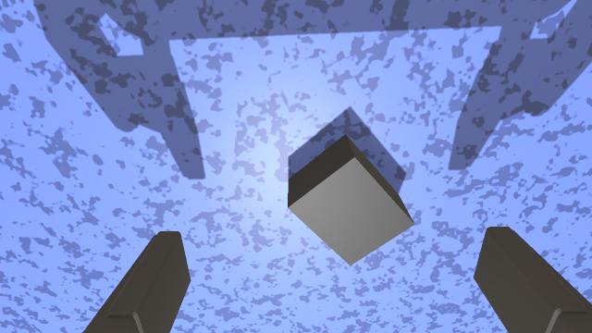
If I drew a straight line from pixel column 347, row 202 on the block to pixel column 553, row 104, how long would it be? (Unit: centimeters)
approximately 8.6cm
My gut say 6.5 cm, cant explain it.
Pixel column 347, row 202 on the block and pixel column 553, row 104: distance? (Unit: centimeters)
approximately 8.6cm
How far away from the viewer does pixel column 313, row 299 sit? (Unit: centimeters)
approximately 16.9cm
